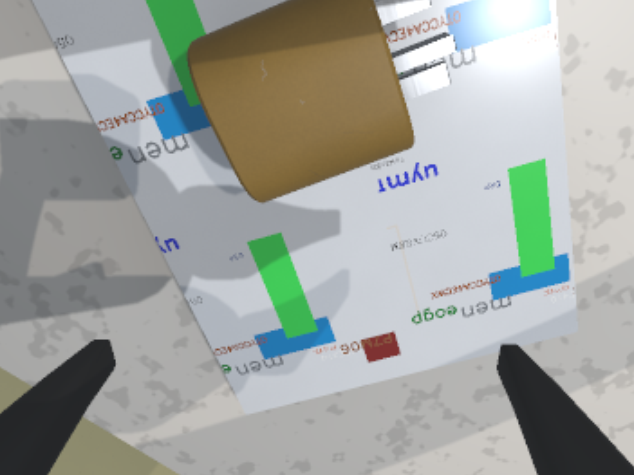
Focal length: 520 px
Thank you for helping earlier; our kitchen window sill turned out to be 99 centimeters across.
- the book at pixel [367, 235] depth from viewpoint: 19.3 centimeters
